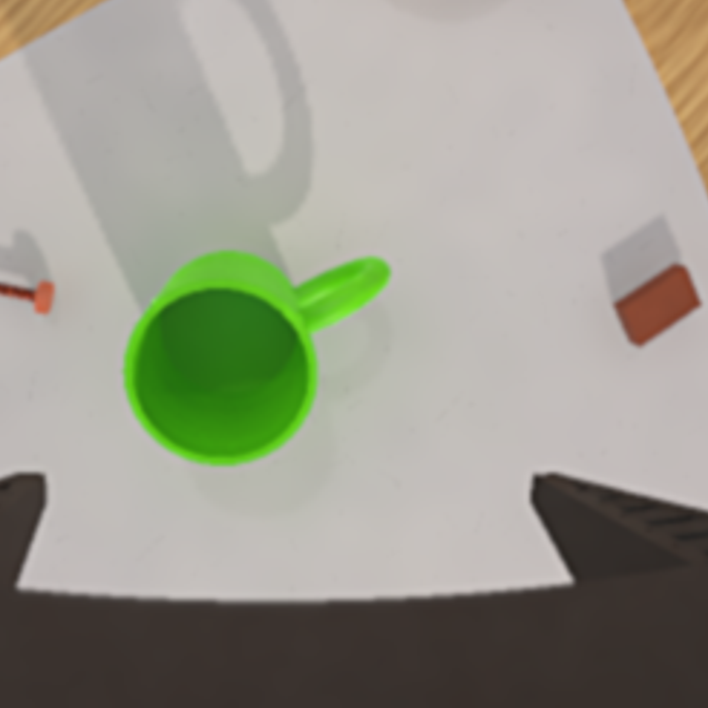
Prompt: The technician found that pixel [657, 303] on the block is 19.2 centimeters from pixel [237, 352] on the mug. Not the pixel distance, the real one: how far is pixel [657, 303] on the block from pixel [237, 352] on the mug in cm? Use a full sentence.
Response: A straight line from pixel [657, 303] on the block to pixel [237, 352] on the mug would be 19.2 centimeters long.

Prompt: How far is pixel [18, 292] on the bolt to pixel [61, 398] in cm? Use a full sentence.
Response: As the crow flies, pixel [18, 292] on the bolt to pixel [61, 398] is 5.3 centimeters.

